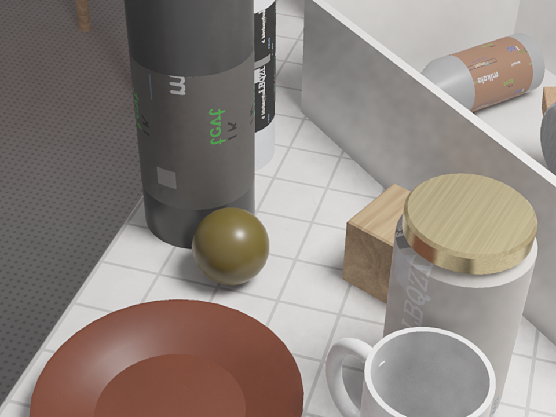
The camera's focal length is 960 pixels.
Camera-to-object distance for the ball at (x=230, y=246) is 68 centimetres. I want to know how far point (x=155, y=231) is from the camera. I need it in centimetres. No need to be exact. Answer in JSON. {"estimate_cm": 76}
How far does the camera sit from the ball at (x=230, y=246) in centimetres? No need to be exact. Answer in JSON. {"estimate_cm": 68}
